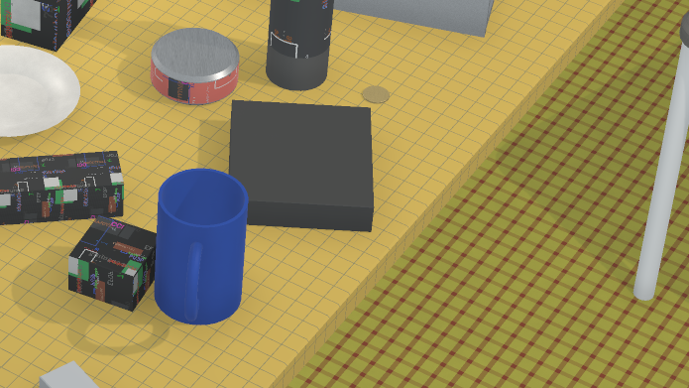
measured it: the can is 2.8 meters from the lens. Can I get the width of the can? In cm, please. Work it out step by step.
Depth = 280.0 cm (given)
Edges: (151, 66), (238, 66)
Apparent span = 238 - 151 = 87 px
Focal length ≈ 2490 px
True span = depth × apparent span / focal length = 280.0 × 87 / 2490 = 9.8 cm
